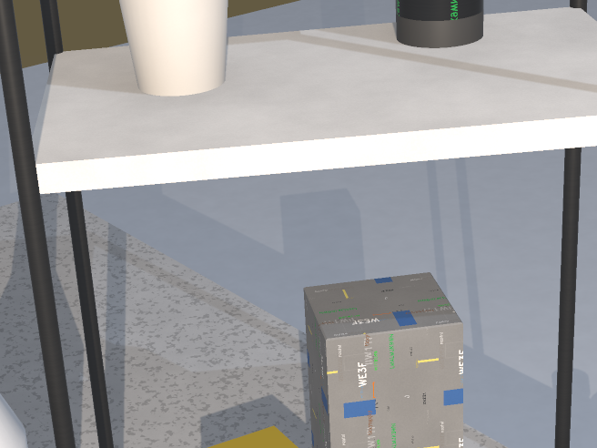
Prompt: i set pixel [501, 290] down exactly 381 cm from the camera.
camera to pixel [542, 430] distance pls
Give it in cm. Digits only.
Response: 312

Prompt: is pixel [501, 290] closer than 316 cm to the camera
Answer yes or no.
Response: No

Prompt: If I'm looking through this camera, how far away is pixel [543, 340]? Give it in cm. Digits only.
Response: 353

